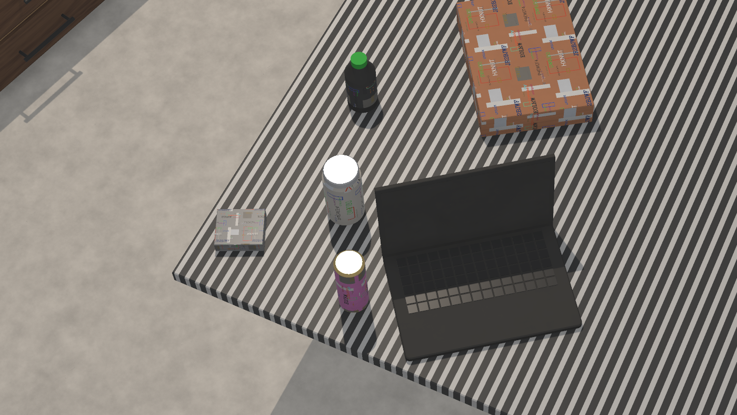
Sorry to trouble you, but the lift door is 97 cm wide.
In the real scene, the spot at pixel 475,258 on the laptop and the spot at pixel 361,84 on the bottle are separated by 39 cm, point to point.
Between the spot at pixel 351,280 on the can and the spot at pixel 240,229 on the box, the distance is 28 cm.
